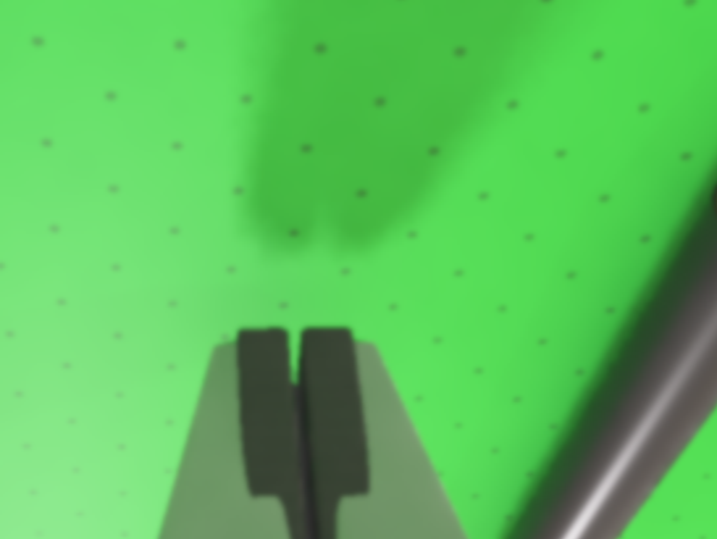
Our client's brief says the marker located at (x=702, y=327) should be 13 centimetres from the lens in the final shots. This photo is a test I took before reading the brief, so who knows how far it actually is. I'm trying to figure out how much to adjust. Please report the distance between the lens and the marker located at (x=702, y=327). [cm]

Around 11.8 centimetres.

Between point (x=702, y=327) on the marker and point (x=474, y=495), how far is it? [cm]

Somewhere around 5.8 centimetres.

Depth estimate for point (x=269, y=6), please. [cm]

Approximately 9.3 centimetres.

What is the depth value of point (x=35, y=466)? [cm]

Point (x=35, y=466) sits about 15 centimetres away.

